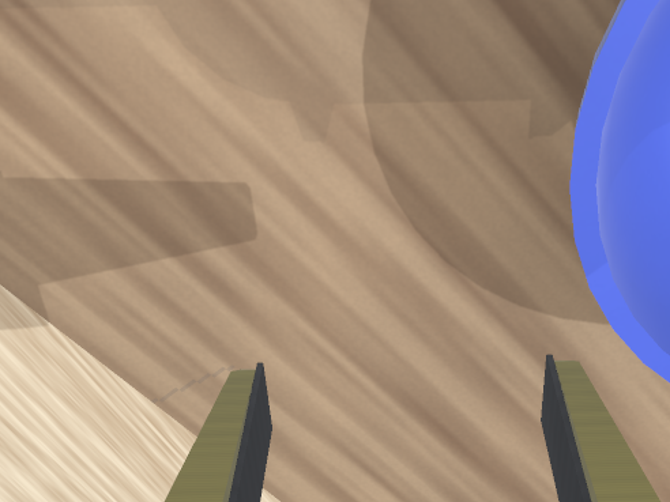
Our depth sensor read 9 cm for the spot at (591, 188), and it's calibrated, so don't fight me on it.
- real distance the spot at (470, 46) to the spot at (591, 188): 3 cm.
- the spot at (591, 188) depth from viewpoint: 9 cm.
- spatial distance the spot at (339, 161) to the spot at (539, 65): 3 cm.
